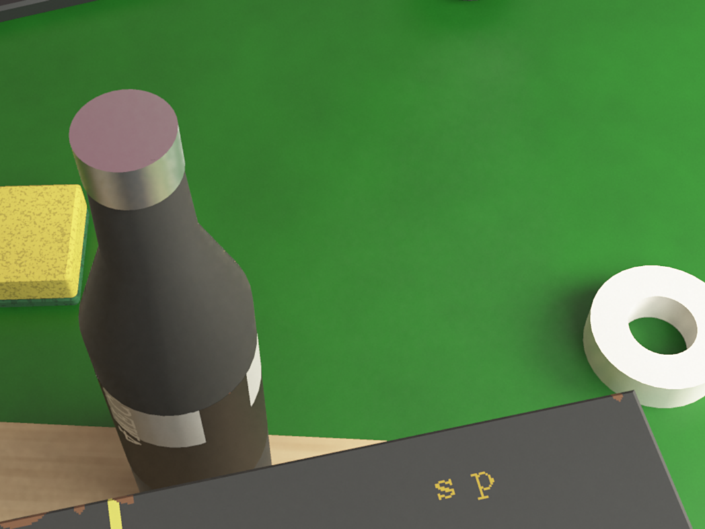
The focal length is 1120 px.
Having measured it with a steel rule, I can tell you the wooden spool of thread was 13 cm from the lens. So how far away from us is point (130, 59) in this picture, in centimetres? It's about 64.1 cm away.
